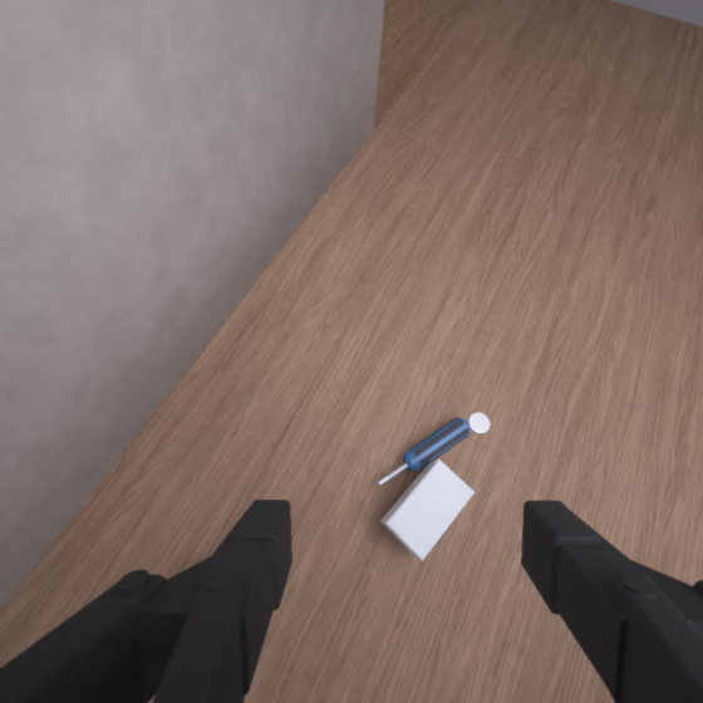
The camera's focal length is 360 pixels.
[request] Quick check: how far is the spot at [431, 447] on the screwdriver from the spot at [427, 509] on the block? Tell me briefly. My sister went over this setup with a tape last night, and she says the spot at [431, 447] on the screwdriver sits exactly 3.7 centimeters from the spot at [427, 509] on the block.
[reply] Straight line: 3.7 centimeters.
